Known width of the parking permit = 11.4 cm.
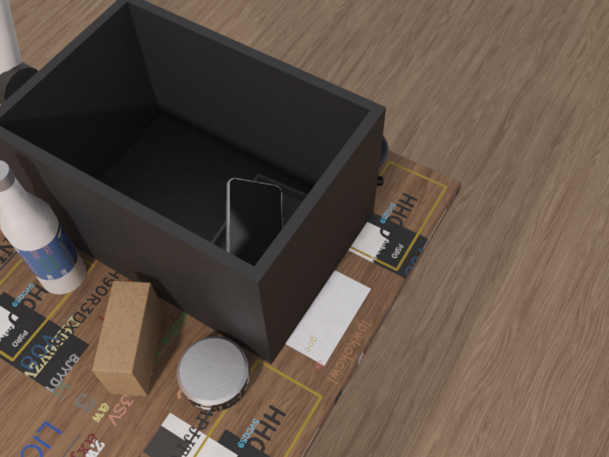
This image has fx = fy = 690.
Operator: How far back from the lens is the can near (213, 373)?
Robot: 81.1 cm
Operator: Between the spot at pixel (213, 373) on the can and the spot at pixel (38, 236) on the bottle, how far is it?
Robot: 25.7 cm
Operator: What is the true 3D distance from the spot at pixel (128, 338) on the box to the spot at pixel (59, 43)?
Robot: 185.1 cm
